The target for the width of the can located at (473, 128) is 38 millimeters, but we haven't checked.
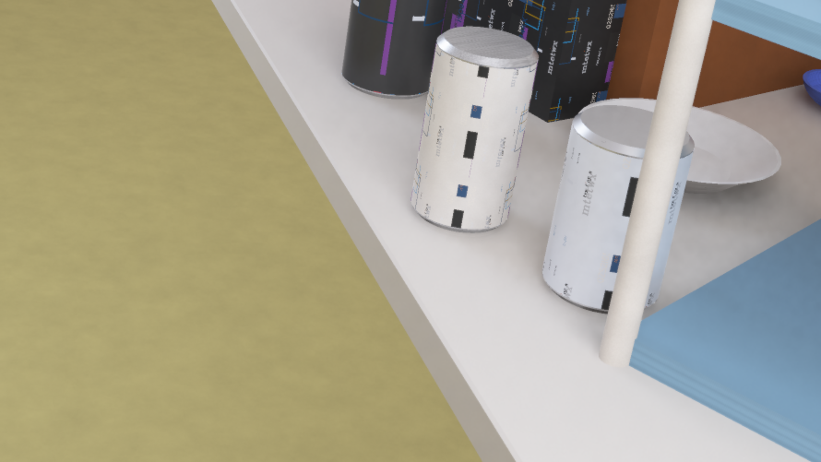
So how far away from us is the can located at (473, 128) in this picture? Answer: 936 millimeters
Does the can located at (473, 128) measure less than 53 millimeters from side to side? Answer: nope
